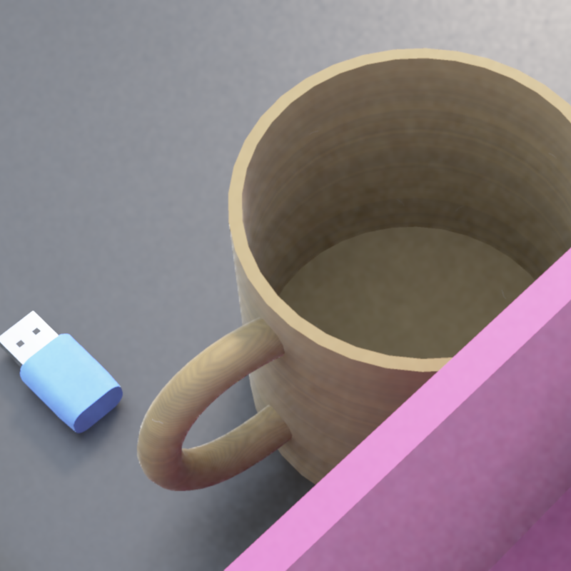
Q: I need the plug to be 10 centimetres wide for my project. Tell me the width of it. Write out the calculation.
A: Depth ≈ 38.8 cm
Edges: (35, 393), (81, 347)
Span in pixels = √((81 − 35)² + (393 − 347)²) = 65 px
Focal length ≈ 1510 px
Real span = depth × span in pixels ÷ focal length = 38.8 × 65 ÷ 1510 = 1.7 cm
